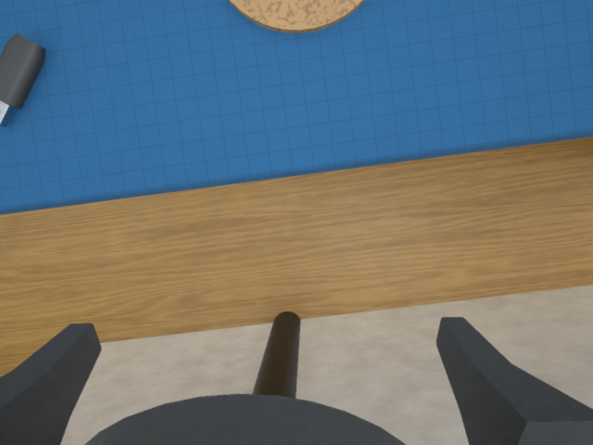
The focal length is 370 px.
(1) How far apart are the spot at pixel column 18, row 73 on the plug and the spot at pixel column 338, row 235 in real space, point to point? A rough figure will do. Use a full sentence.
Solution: A straight line from the spot at pixel column 18, row 73 on the plug to the spot at pixel column 338, row 235 would be 0.98 m long.
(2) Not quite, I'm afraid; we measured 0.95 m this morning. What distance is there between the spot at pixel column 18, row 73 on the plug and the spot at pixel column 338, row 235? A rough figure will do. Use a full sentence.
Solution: Going straight from the spot at pixel column 18, row 73 on the plug to the spot at pixel column 338, row 235 covers 0.95 m.
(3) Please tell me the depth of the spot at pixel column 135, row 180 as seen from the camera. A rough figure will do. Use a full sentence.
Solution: The spot at pixel column 135, row 180 sits 0.19 m from the camera.
